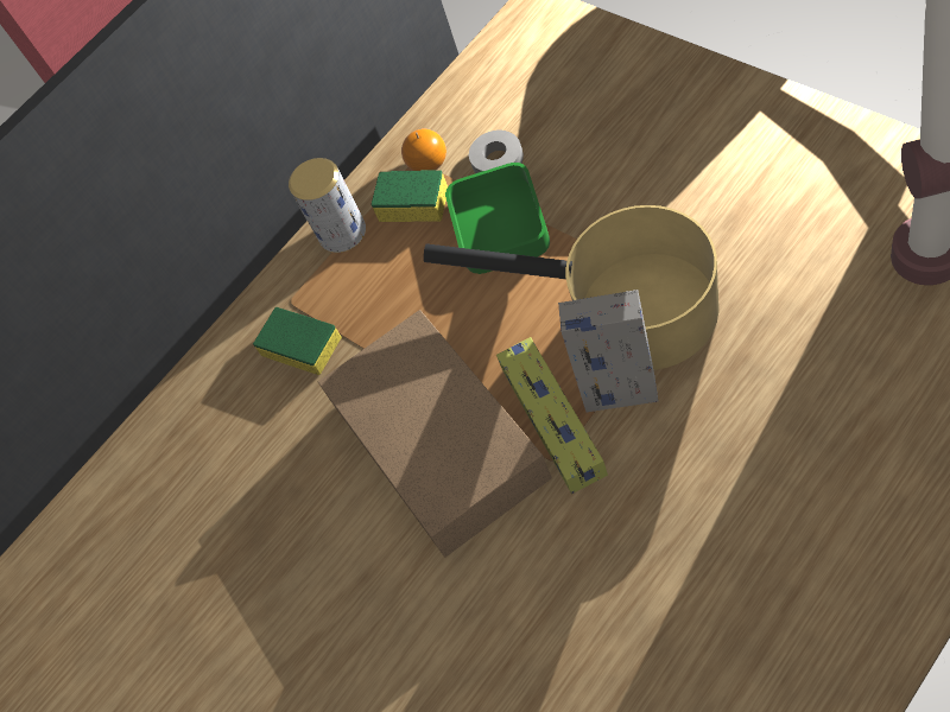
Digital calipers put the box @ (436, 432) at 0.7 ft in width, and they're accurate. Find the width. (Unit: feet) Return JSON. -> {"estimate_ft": 0.7}
